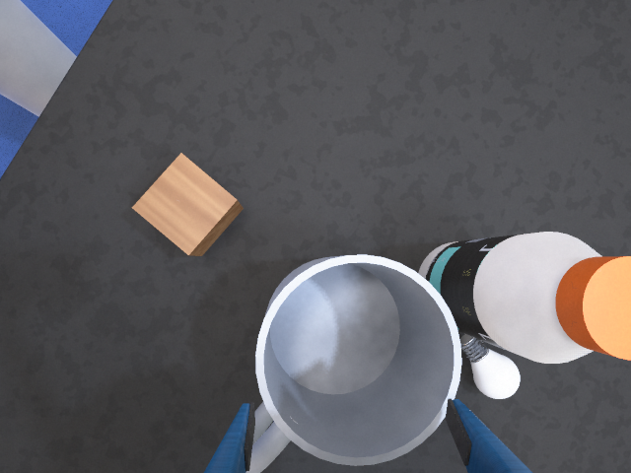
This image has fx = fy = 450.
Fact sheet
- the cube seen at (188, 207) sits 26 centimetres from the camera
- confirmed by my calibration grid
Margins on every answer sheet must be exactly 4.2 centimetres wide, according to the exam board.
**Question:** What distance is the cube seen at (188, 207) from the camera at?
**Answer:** 26 centimetres

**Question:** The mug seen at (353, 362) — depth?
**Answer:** 30 centimetres

